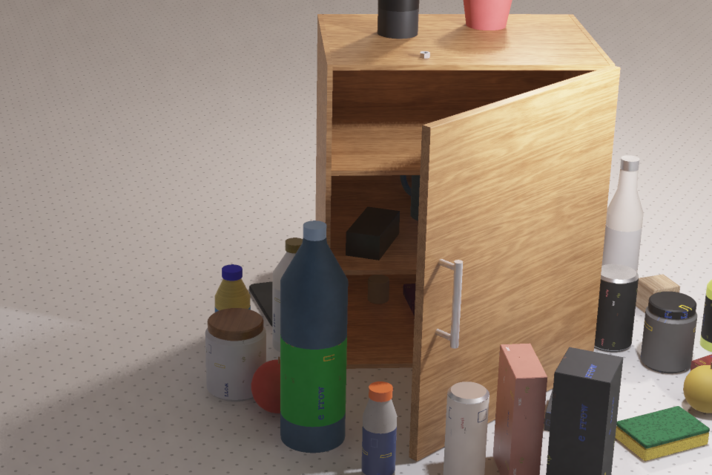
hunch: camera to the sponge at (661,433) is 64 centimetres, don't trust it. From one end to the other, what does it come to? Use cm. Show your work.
Distance from the camera ≈ 197.9 cm
Endpoints: (622, 443), (701, 423)
Span in the image = √((701 − 622)² + (443 − 423)²) = 81 px
Focal length ≈ 1460 px
Actual span = distance from the camera × span in the image ÷ focal length = 197.9 × 81 ÷ 1460 = 11.0 cm
